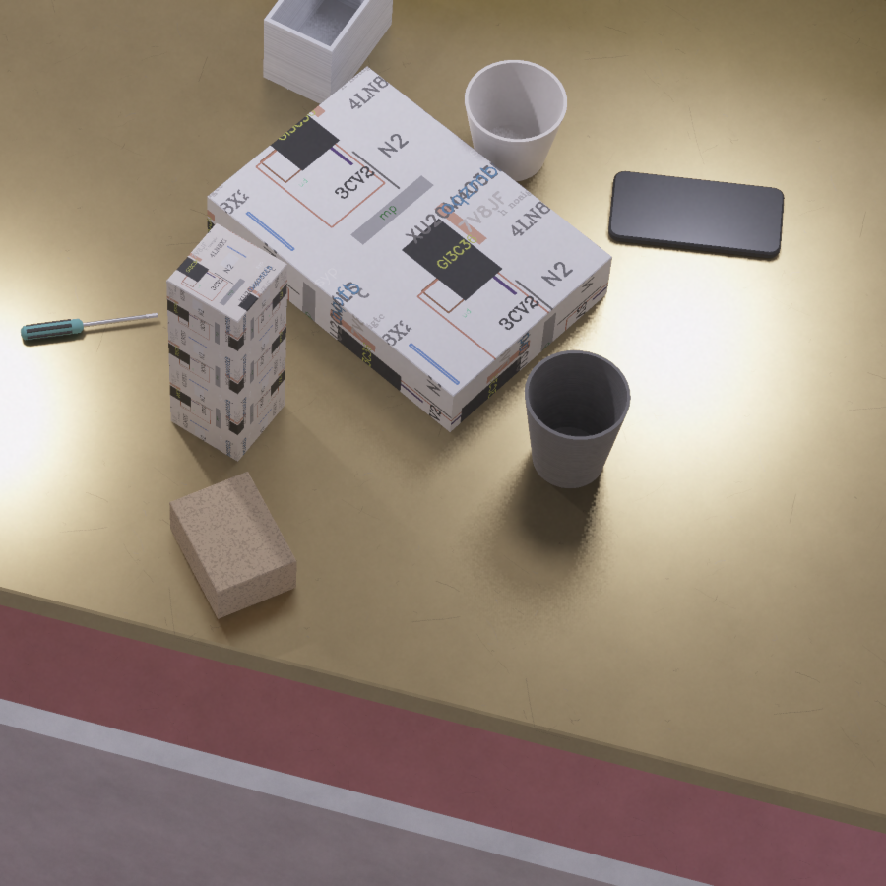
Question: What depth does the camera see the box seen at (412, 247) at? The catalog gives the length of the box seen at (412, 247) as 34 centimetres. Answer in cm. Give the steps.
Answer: Real span = 34.0 cm (from the question)
Opposite edges: (279, 138), (540, 352)
Span in pixels = √((540 - 279)² + (352 - 138)²) = 338 px
Focal length ≈ 3610 px
Distance = focal length · real span / span in pixels = 3610 · 34.0 / 338 = 363.1 cm
